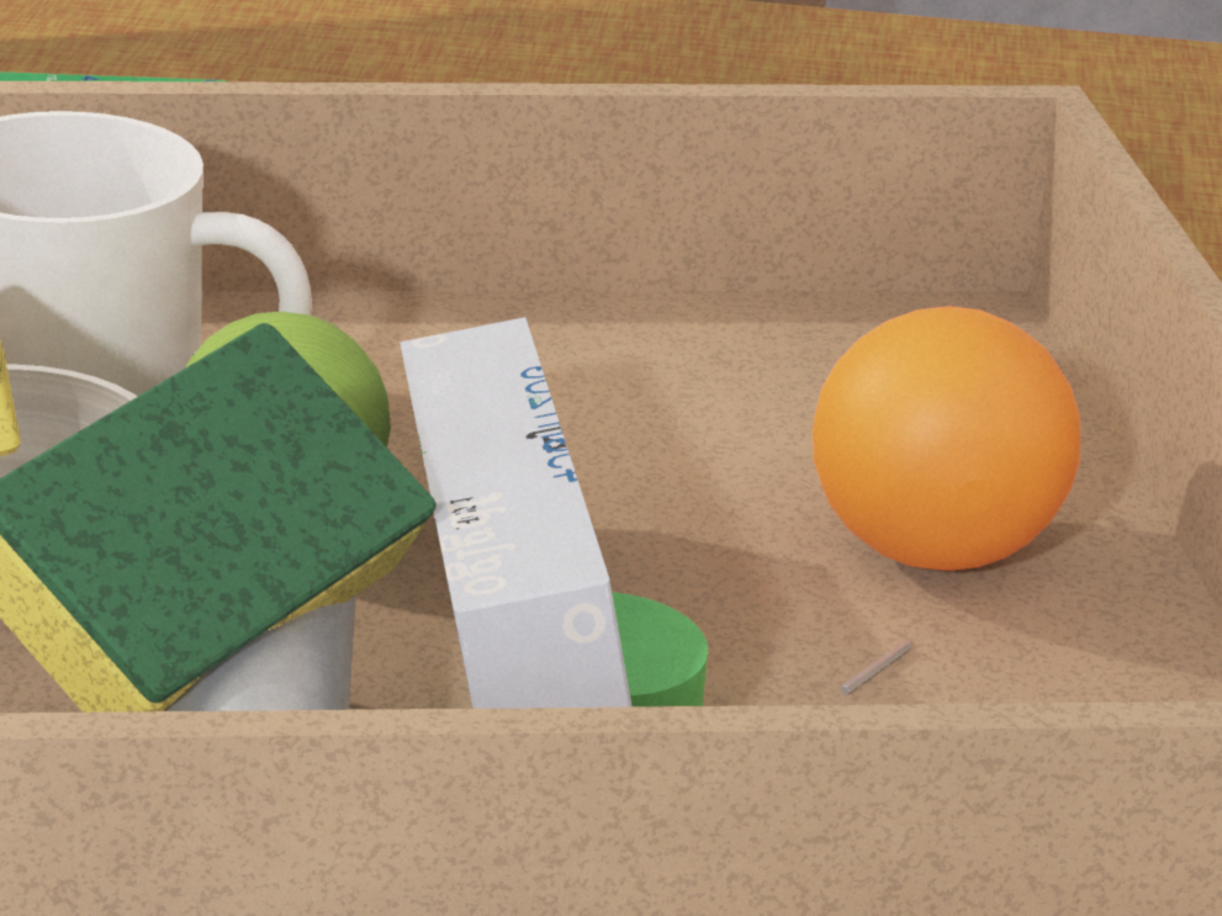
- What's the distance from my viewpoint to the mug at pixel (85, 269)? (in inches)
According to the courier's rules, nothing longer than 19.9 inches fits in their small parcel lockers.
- Roughly 37.3 inches.
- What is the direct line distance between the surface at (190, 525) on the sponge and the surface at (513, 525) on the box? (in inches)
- About 3.2 inches apart.
